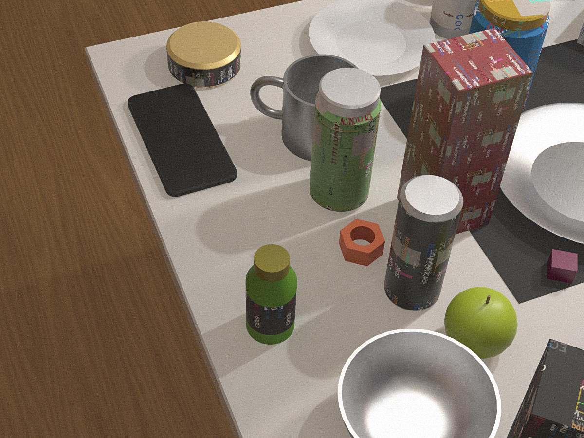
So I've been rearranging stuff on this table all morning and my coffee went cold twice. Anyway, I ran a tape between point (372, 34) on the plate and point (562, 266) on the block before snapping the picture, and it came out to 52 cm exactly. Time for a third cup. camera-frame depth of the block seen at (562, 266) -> About 114 cm.
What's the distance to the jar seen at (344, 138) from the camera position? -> About 111.2 cm.
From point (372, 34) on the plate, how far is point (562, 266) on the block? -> 52 cm.
